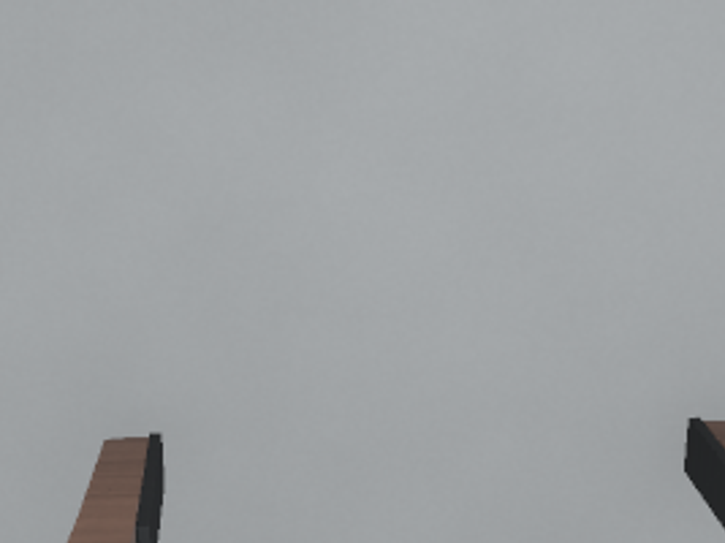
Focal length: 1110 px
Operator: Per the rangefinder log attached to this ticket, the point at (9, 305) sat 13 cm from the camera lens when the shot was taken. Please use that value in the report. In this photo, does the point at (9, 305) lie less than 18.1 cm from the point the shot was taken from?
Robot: Yes.
